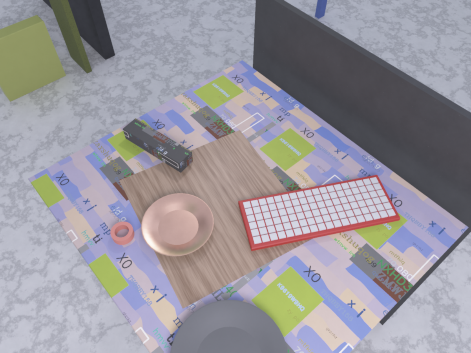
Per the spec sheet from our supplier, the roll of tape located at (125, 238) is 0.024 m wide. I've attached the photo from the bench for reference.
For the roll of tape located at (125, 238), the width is 0.024 m.
